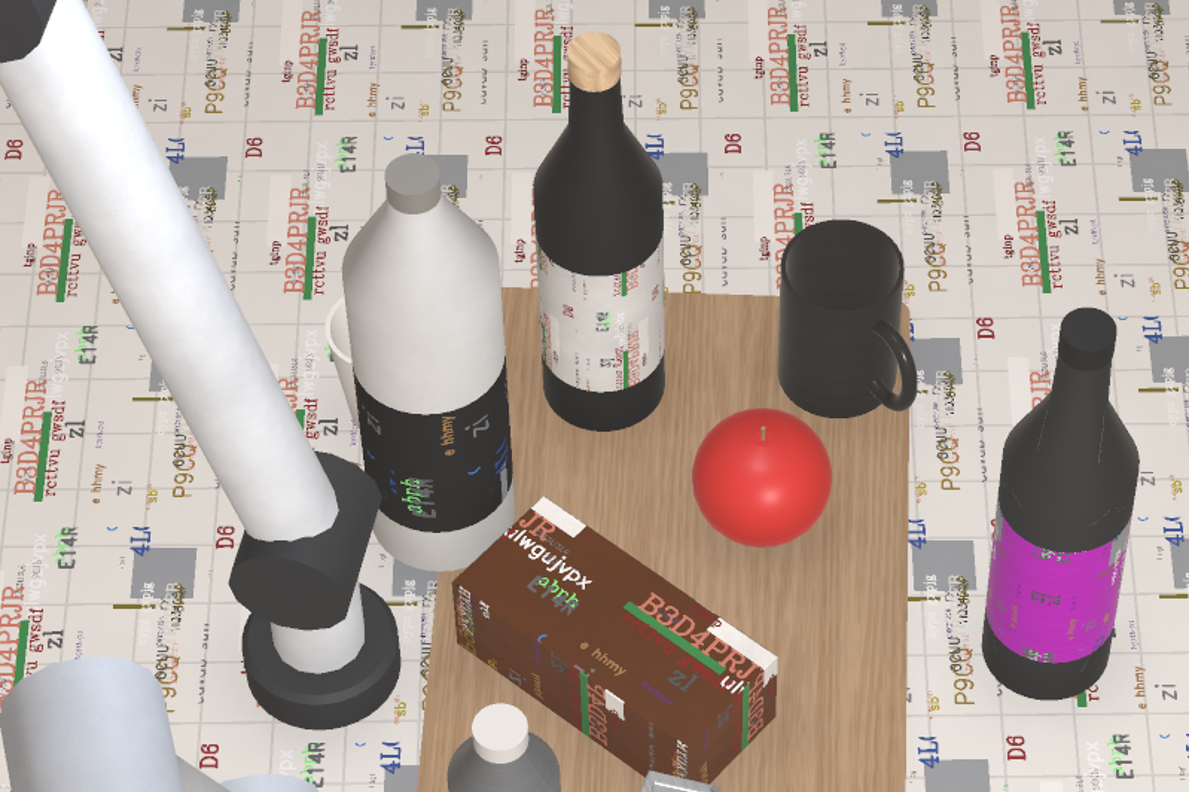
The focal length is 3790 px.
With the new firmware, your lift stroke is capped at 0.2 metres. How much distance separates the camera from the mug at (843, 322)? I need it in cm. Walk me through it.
Physical span ≈ 7.6 cm
Edges: (778, 326), (901, 311)
Span in the image = √((901 − 778)² + (326 − 311)²) = 124 px
Depth = focal length × physical span / span in the image = 3790 × 7.6 / 124 = 232.3 cm
